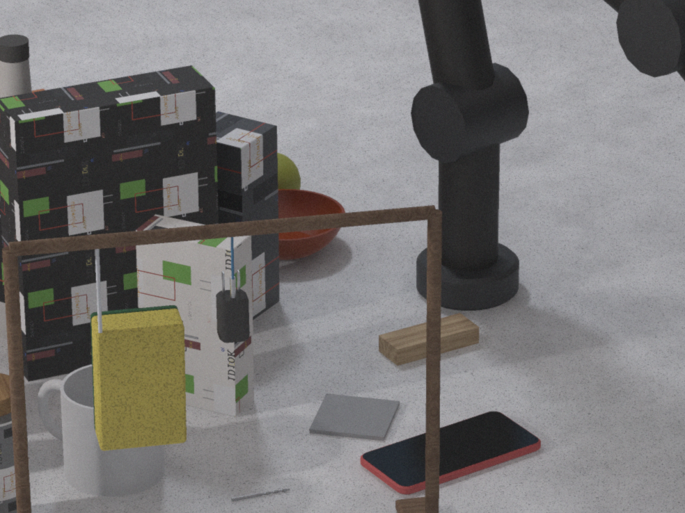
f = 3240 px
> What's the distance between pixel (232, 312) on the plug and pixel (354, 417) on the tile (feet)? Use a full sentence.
The straight-line distance between pixel (232, 312) on the plug and pixel (354, 417) on the tile is 1.3 feet.
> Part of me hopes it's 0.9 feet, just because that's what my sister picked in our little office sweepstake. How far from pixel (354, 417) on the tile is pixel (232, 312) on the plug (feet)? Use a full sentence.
Pixel (232, 312) on the plug and pixel (354, 417) on the tile are 1.3 feet apart.
